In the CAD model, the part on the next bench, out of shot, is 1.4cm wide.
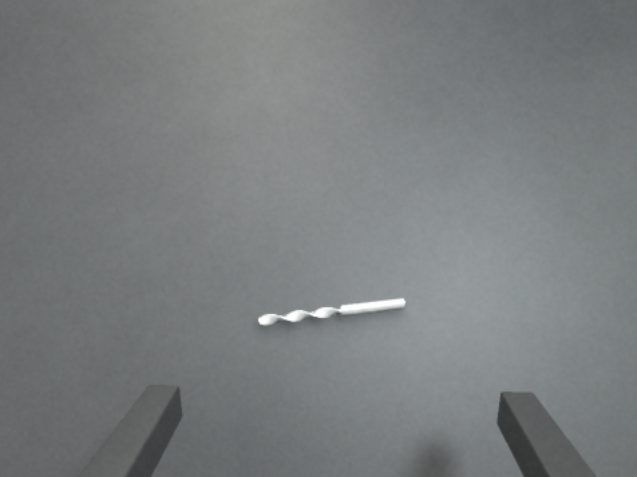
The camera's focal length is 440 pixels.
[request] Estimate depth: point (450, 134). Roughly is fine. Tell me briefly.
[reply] Approximately 21cm.
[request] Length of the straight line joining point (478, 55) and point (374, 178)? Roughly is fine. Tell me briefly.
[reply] ~10cm
